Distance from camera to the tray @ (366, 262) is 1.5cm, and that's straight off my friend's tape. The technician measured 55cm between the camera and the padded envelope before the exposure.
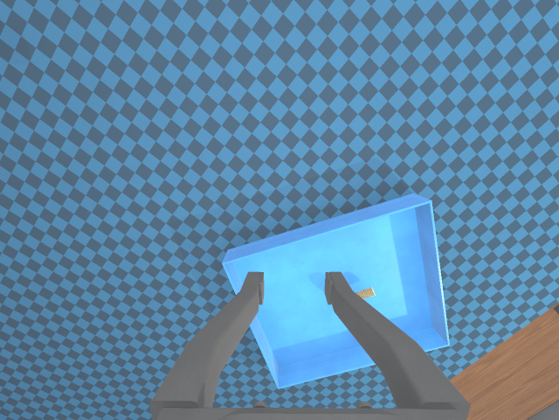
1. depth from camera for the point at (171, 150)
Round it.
approx. 26cm
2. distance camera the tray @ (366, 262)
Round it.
1.5cm can't be right. It looks like about 30cm.
